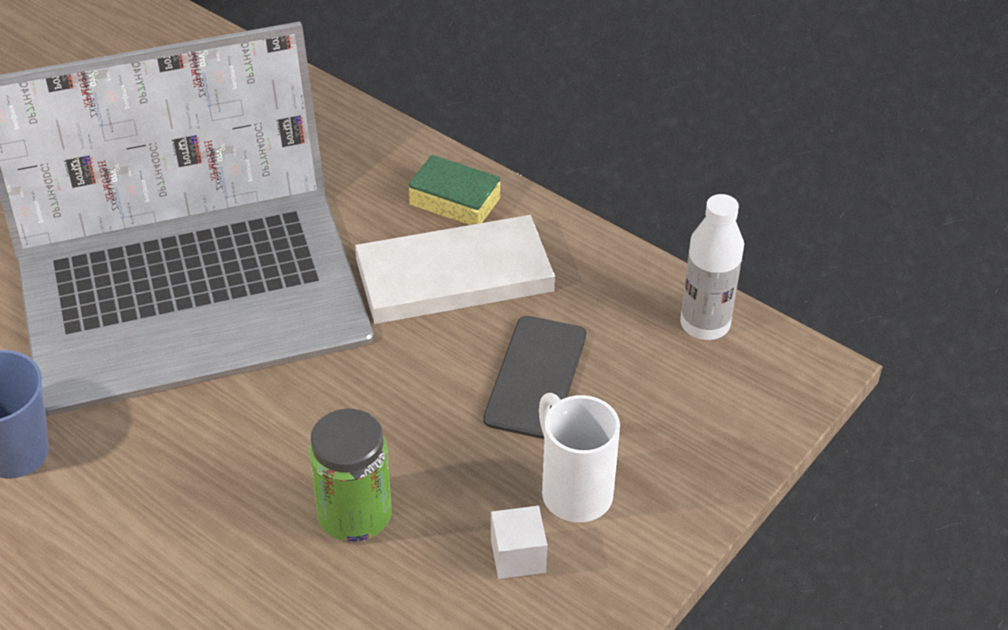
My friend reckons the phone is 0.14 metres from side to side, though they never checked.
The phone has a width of 0.07 metres.
